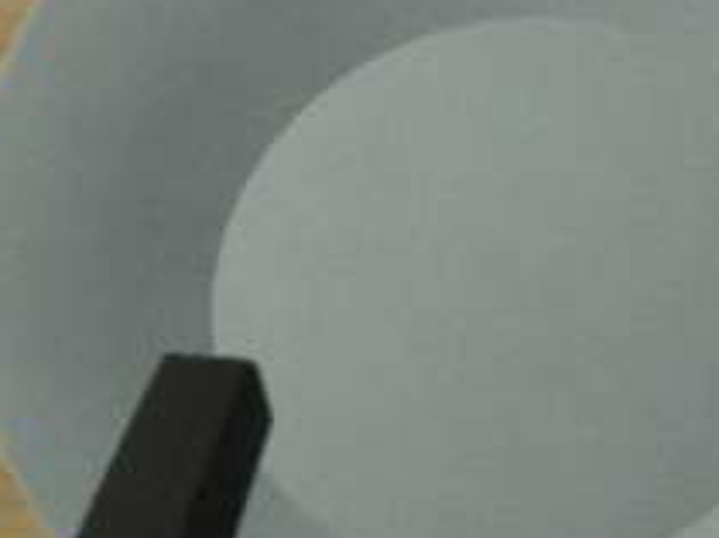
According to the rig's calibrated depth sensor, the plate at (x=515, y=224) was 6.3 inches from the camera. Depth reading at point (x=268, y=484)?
7.4 inches
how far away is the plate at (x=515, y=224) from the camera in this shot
6.3 inches
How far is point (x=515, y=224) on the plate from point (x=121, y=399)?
3.7 inches
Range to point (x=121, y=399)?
6.8 inches
